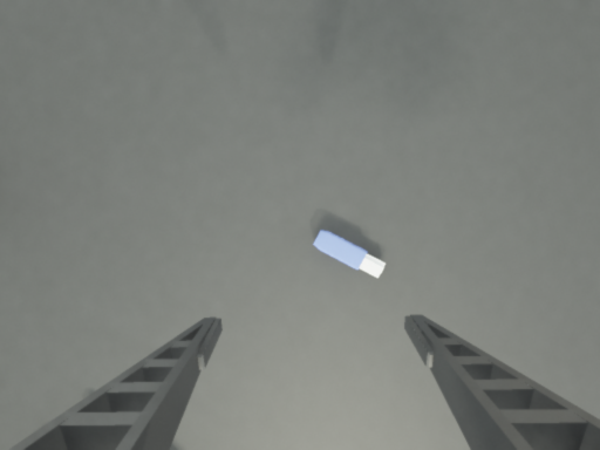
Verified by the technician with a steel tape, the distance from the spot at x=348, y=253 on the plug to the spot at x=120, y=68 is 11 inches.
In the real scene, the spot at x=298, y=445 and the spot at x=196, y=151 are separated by 10 inches, point to point.
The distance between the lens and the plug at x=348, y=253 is 8 inches.
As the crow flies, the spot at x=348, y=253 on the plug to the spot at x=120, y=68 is 11 inches.
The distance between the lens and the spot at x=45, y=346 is 10 inches.
